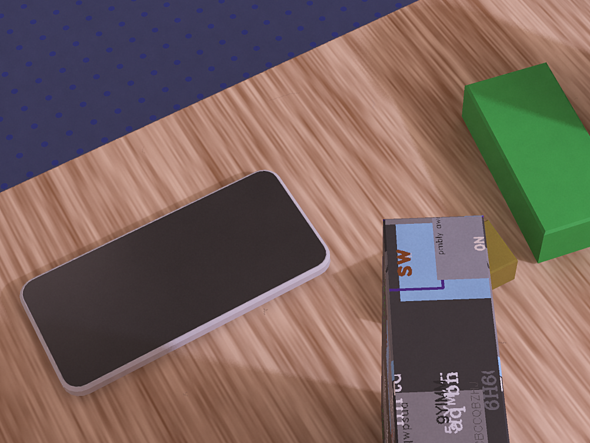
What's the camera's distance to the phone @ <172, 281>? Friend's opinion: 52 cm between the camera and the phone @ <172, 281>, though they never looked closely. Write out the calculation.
Real size ≈ 15.1 cm
Edges: (42, 345), (304, 213)
Size in the image = √((304 − 42)² + (345 − 213)²) = 293 px
Focal length ≈ 1180 px
Depth = focal length × real size ÷ size in the image = 1180 × 15.1 ÷ 293 = 60.8 cm
